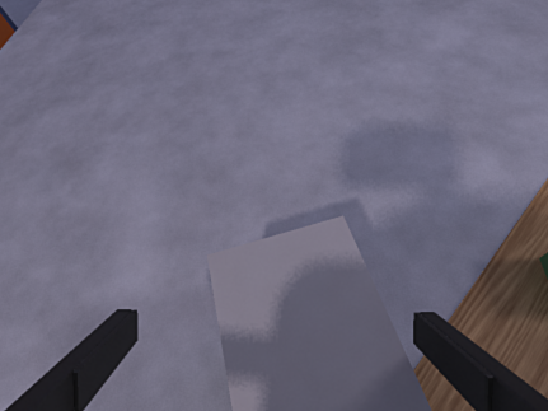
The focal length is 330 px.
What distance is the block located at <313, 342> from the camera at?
11.8 cm
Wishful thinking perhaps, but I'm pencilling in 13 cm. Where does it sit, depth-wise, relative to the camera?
11.8 cm
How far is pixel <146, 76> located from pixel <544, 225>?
36.6 cm
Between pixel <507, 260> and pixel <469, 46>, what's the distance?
21.1 cm
